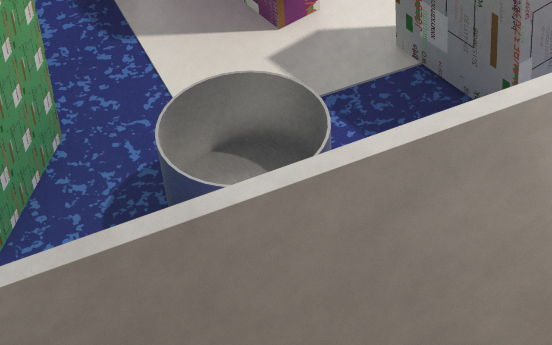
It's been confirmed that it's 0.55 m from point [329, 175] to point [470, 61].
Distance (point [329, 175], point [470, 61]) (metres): 0.55
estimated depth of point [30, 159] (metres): 1.79
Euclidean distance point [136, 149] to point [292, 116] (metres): 0.19
